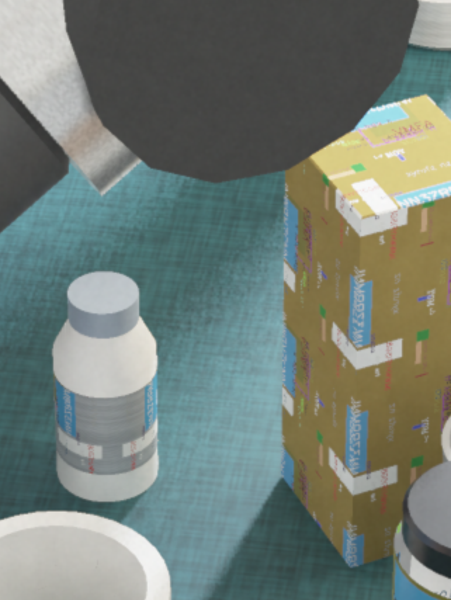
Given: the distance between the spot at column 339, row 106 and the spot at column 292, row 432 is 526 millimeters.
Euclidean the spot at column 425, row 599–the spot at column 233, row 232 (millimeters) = 420
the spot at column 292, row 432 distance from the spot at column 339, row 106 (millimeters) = 526
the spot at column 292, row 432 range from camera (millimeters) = 1600
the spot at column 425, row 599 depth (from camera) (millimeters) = 1405
